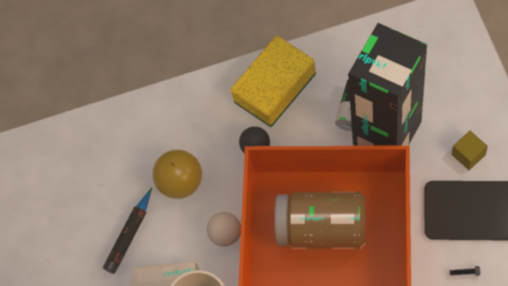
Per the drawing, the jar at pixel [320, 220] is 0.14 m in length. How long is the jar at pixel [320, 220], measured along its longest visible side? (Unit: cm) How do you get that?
Real size = 14.0 cm (given)
Answer: 14.0 cm
